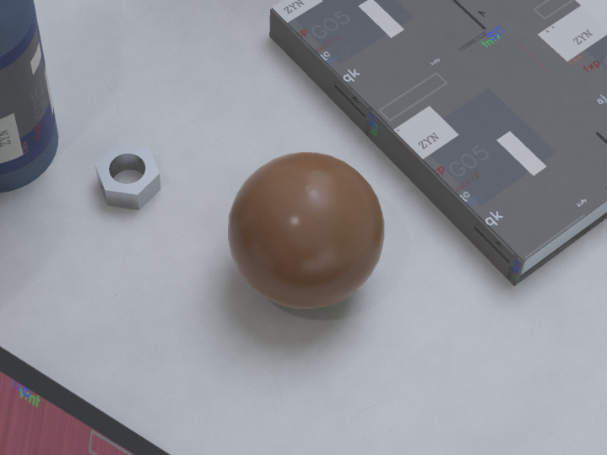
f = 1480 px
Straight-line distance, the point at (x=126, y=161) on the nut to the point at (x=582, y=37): 0.224 metres.
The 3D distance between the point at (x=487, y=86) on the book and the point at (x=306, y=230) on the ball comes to 0.14 metres.
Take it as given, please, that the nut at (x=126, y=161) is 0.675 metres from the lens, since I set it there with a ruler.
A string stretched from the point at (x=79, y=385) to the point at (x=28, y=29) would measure 0.15 metres.
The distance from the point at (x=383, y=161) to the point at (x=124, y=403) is 0.167 metres.
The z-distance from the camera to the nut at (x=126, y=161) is 0.675 metres.
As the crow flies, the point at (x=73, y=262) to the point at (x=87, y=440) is 0.131 metres.
